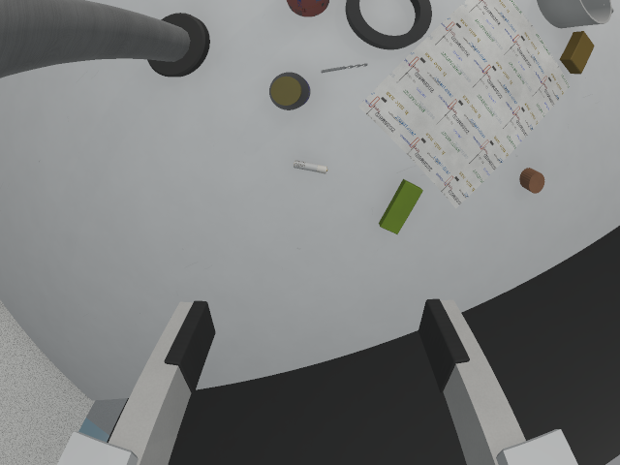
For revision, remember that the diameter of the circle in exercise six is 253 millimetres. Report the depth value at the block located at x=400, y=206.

405 millimetres

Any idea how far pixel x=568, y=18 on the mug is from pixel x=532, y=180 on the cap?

258 millimetres

